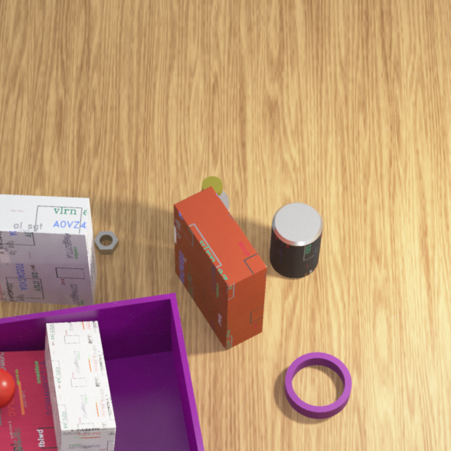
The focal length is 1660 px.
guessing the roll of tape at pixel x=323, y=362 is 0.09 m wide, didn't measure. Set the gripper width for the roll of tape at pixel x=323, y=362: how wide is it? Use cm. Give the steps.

Distance ≈ 238.1 cm
Edges: (285, 381), (350, 389)
Size in pixels = √((350 - 285)² + (389 - 381)²) = 65 px
Actual size = distance × size in pixels / focal length = 238.1 × 65 / 1660 = 9.3 cm
